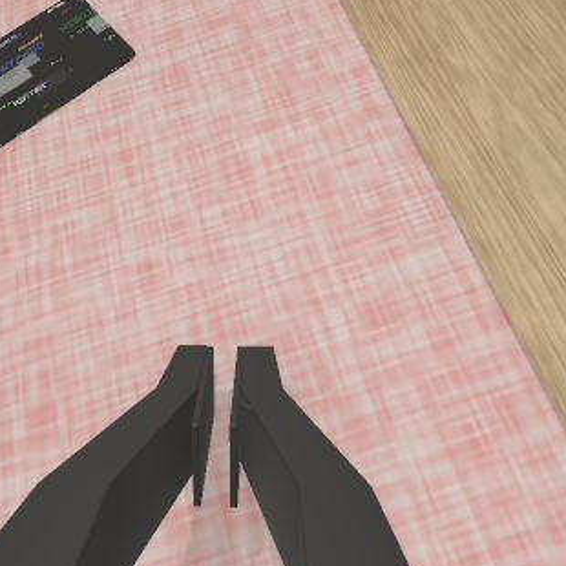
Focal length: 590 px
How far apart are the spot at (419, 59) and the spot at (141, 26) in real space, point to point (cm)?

95.8 centimeters

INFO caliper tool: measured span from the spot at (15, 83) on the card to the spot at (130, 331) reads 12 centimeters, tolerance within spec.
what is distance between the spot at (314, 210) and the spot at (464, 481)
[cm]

8.5 centimeters

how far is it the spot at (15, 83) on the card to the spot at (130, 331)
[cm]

12 centimeters

